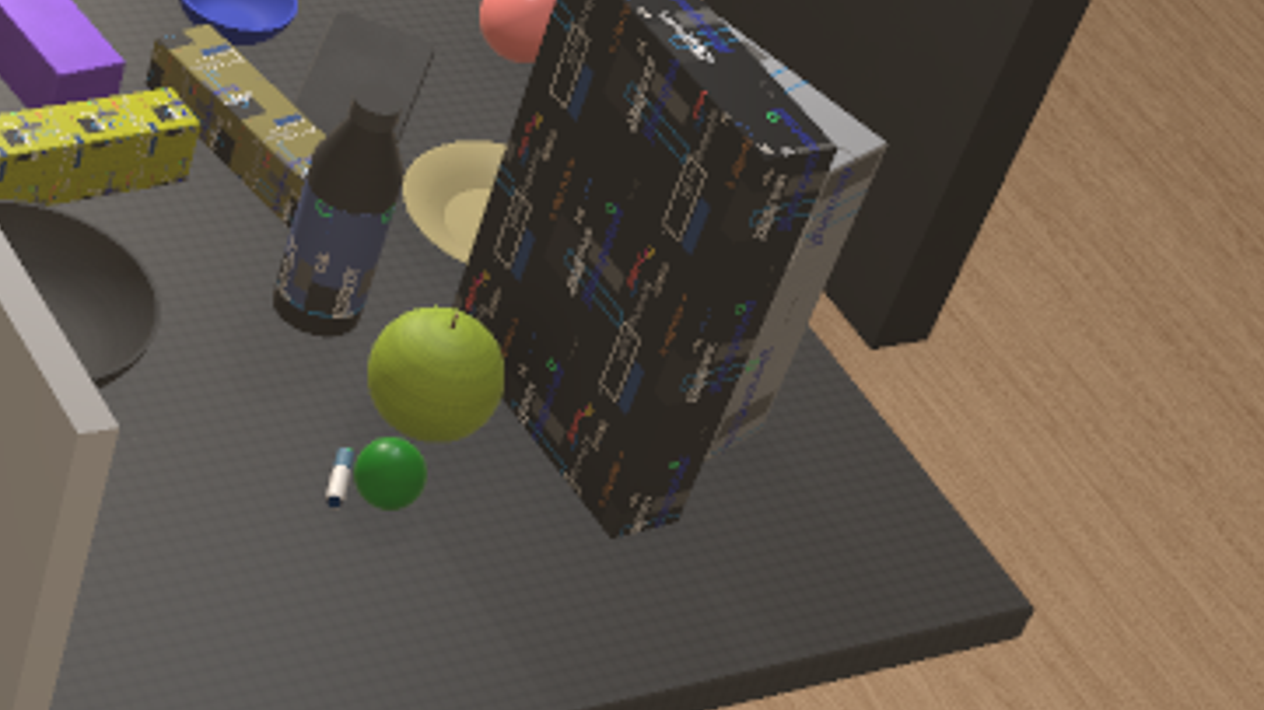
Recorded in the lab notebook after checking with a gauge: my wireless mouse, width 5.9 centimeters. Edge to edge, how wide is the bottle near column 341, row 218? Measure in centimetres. 5 centimeters.
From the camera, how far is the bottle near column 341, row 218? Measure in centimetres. 186 centimeters.
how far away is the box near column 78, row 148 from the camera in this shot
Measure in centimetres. 192 centimeters.
